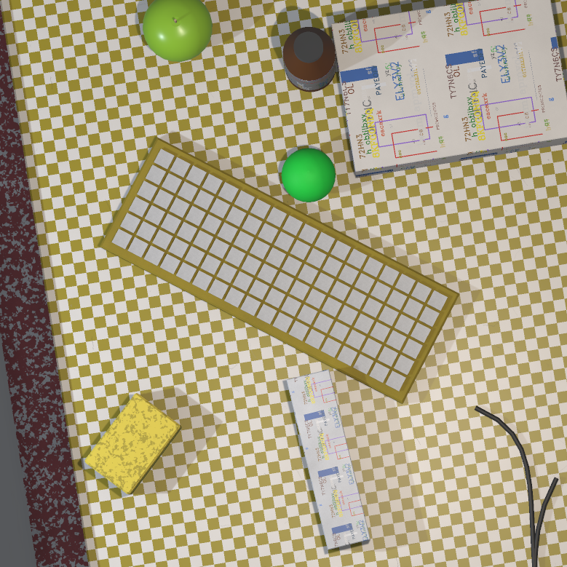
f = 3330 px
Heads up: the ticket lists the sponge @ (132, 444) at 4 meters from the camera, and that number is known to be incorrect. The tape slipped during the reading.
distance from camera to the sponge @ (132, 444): 3.5 meters
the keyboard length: 0.4 meters
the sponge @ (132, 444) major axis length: 0.1 meters
